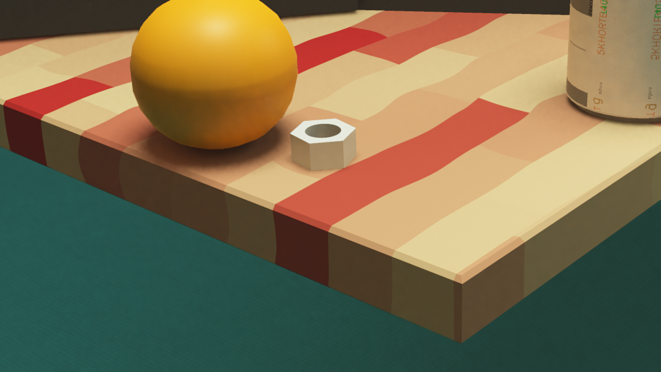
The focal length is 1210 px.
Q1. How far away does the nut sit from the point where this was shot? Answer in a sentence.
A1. The nut sits about 53.1cm away.

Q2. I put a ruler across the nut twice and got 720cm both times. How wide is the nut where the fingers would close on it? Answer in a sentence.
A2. About 2.9cm, going by the photo. Is 720cm a typo?

